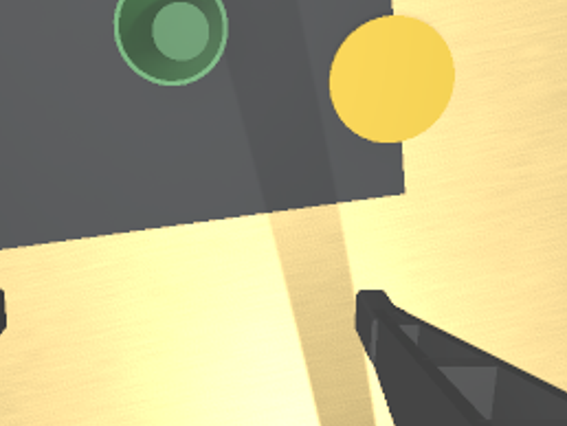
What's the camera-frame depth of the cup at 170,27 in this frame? The camera is 43.2 cm from the cup at 170,27.
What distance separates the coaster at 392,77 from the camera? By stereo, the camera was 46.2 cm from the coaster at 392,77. The stated value is 46.2 cm.
